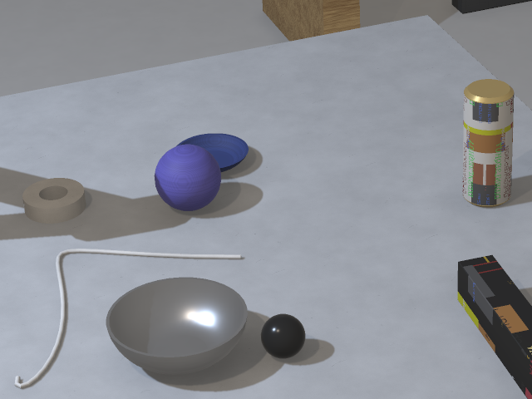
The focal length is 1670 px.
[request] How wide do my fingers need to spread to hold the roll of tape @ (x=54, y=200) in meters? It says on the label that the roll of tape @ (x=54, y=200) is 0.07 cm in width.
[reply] About 0.07 metres, going by the photo. Is 0.07 cm a typo?
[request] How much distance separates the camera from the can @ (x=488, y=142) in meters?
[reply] around 1.78 metres
